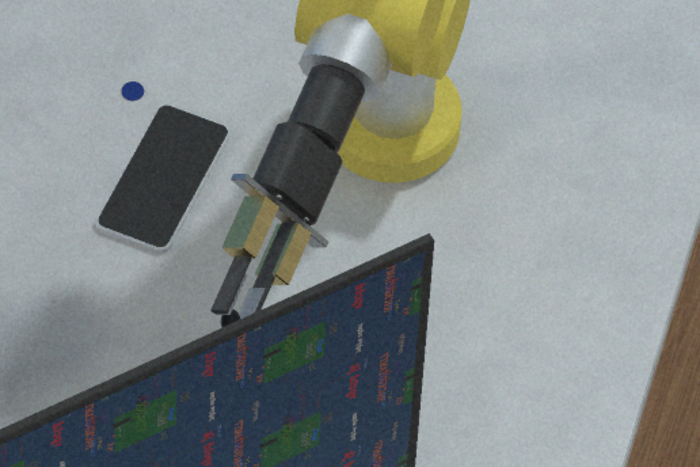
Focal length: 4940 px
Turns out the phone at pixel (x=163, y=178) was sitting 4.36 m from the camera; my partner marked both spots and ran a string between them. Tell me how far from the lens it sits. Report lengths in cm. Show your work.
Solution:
Depth ≈ 436.0 cm (your figure)
There's nothing to calculate: the depth is 436.0 cm.
